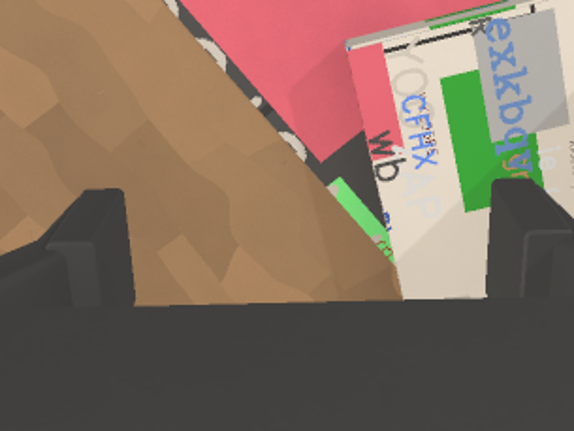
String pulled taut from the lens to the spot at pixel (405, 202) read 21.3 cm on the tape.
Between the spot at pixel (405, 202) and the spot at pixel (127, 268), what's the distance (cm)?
Straight line: 11 cm.

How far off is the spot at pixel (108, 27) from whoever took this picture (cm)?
Depth: 20.6 cm.

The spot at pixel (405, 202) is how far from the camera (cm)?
I'll go with the given 21.3 cm.

